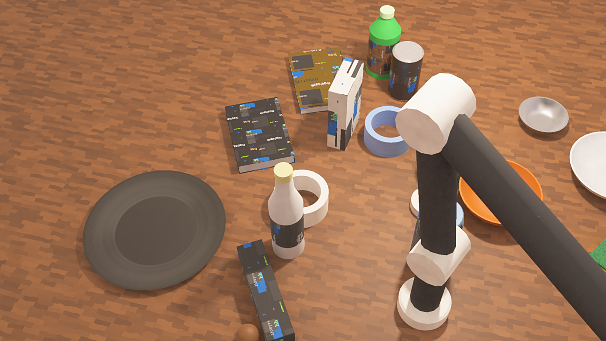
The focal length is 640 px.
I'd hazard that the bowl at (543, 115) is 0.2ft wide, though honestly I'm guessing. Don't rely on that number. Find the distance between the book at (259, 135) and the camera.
about 4.4ft
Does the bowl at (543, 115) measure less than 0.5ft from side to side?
yep
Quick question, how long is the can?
about 0.4ft
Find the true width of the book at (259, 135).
about 0.4ft
